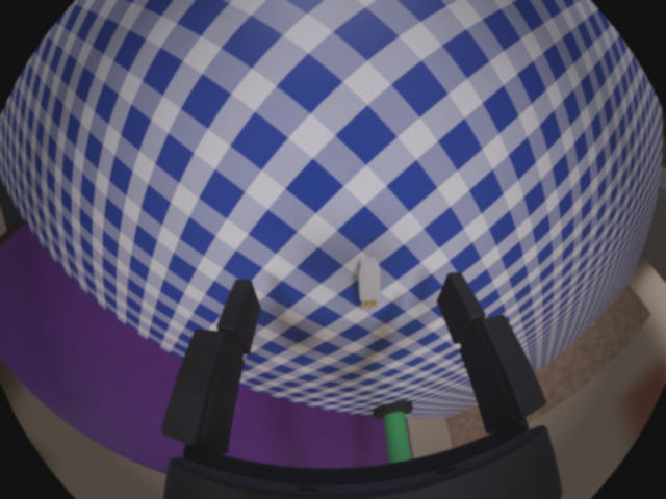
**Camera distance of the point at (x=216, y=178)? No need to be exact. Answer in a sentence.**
In camera coordinates, the point at (x=216, y=178) has a depth of 11 centimeters.

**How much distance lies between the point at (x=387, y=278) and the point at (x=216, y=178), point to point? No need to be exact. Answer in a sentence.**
From the point at (x=387, y=278) to the point at (x=216, y=178) it is 13 centimeters.

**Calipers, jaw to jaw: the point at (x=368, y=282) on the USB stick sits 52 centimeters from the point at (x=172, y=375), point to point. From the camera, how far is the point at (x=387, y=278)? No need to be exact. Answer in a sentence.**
The depth of the point at (x=387, y=278) is 16 centimeters.

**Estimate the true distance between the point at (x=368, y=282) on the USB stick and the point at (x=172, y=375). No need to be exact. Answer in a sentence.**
Taking depth into account, the point at (x=368, y=282) on the USB stick and the point at (x=172, y=375) are 52 centimeters apart.

